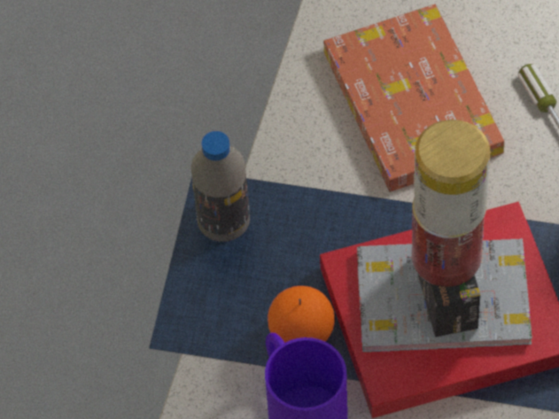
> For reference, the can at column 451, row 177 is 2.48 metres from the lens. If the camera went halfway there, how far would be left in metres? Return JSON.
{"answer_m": 1.24}
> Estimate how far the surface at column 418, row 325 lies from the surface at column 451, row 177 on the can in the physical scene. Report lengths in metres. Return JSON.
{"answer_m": 0.3}
